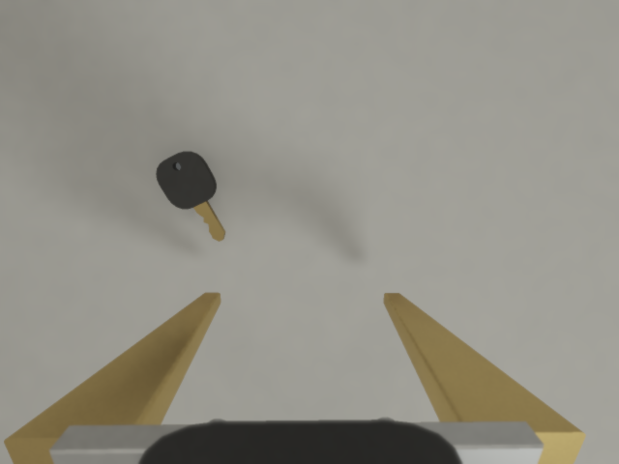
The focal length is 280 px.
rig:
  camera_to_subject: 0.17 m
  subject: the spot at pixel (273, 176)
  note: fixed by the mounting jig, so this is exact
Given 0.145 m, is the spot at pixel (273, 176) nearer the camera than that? no
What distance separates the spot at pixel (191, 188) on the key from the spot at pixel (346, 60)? 0.116 m
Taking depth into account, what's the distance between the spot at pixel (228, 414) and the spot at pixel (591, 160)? 0.313 m
